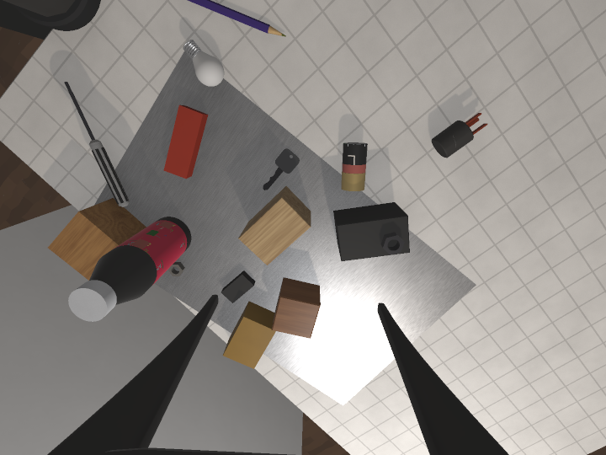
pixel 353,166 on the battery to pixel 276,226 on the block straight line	4 inches
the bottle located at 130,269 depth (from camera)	11 inches
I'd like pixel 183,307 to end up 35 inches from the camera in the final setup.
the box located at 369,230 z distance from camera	13 inches
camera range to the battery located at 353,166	13 inches
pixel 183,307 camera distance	36 inches
